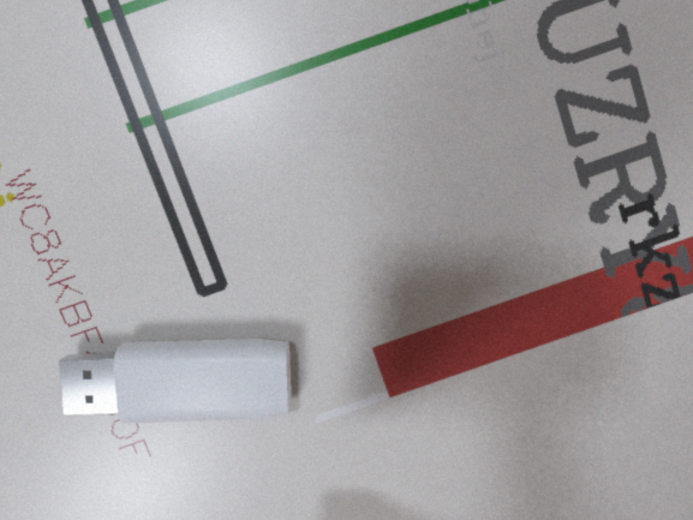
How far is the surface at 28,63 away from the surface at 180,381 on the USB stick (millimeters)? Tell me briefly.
I get 72 millimetres.
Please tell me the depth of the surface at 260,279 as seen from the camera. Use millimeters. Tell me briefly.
I'd estimate 124 millimetres.
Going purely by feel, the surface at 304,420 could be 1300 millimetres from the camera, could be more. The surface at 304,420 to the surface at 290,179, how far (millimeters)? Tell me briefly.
Around 54 millimetres, point to point.
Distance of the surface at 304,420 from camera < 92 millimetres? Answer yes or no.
No.
